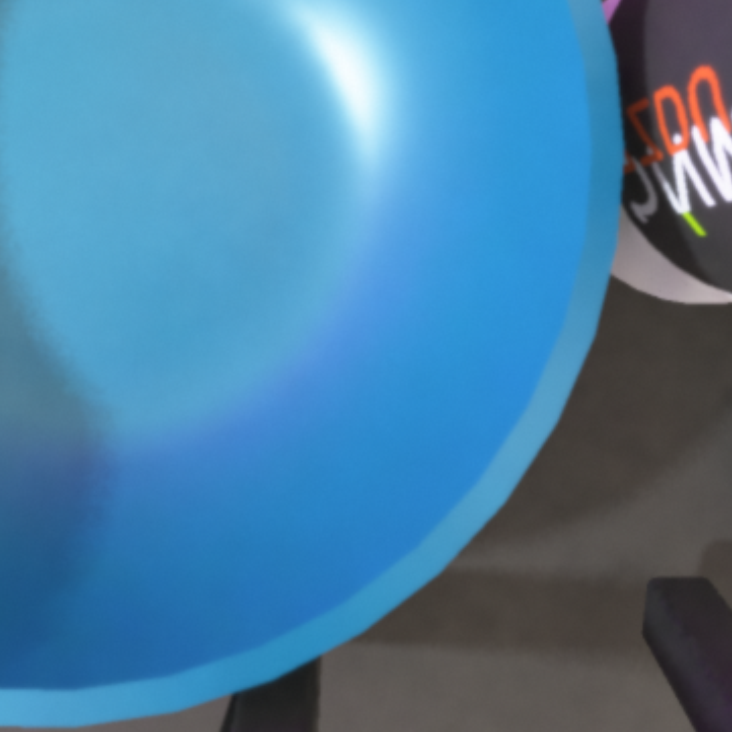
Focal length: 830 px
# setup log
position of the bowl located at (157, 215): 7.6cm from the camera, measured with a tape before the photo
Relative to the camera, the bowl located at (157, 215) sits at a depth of 7.6cm.
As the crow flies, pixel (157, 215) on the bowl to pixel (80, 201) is 0.7cm.
